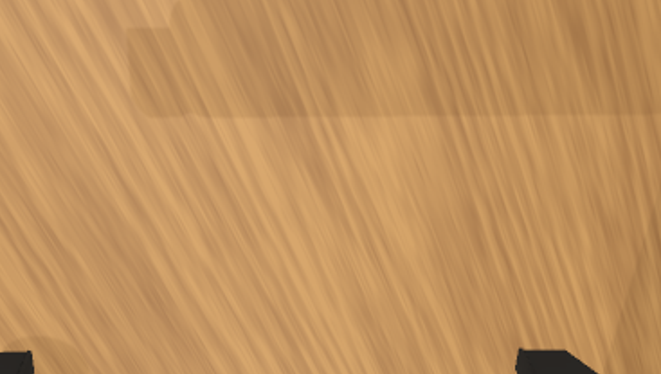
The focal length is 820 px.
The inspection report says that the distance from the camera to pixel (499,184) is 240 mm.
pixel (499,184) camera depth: 240 mm
